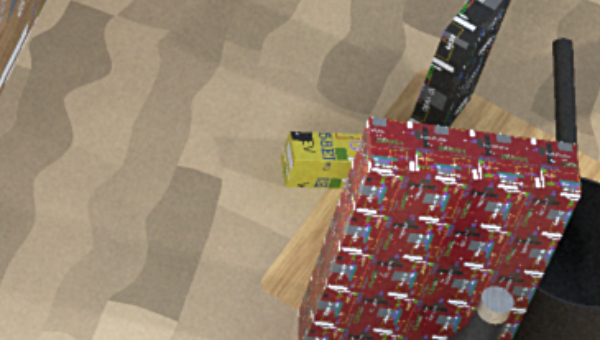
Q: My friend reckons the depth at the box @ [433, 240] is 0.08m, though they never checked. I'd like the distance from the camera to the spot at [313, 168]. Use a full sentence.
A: The spot at [313, 168] is at a depth of 2.73m.
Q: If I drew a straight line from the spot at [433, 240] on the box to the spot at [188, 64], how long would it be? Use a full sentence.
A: The 3D distance between the spot at [433, 240] on the box and the spot at [188, 64] comes to 0.47m.
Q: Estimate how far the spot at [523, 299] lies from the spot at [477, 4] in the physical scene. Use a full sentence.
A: The Euclidean distance from the spot at [477, 4] to the spot at [523, 299] measures 0.36m.
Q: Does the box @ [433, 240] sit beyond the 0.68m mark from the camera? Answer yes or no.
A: Yes
